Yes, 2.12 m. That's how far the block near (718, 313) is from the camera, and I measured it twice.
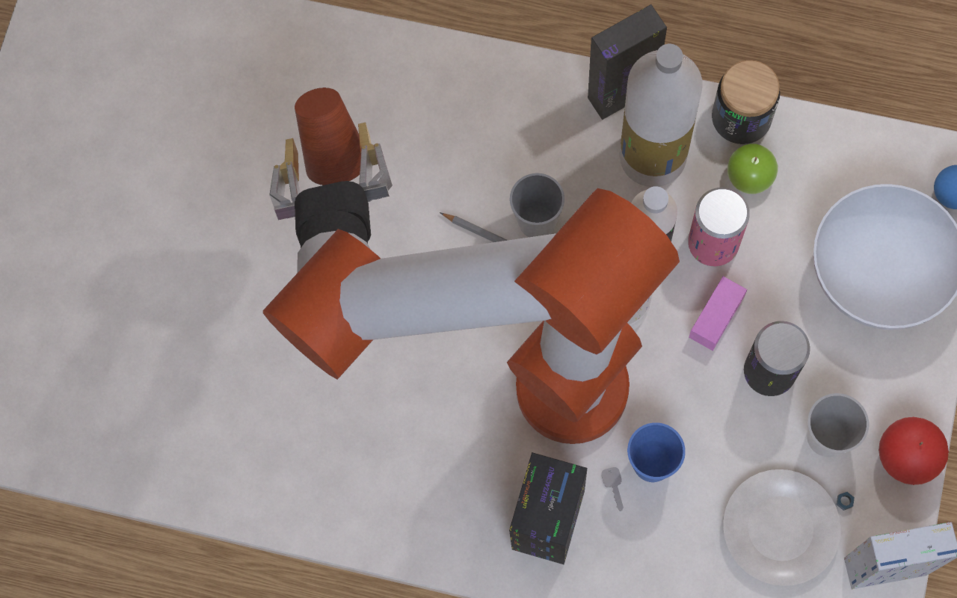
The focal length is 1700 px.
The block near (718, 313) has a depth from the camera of 2.12 m.
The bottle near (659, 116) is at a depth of 1.98 m.
